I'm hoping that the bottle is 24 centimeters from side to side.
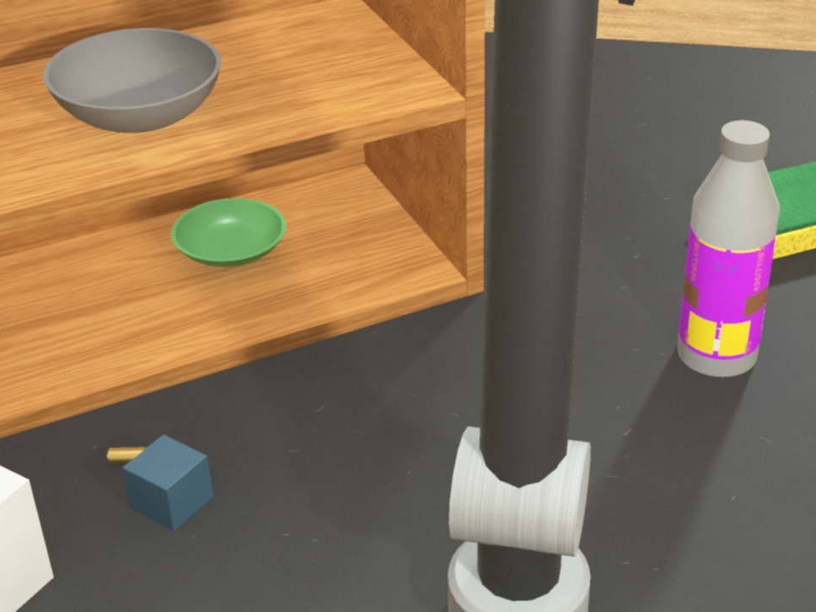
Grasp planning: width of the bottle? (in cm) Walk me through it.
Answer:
Distance ≈ 94.7 cm
Opposite edges: (689, 243), (773, 253)
Size in pixels = √((773 - 689)² + (253 - 243)²) = 85 px
Focal length ≈ 1450 px
True size = distance × size in pixels / focal length = 94.7 × 85 / 1450 = 5.6 cm
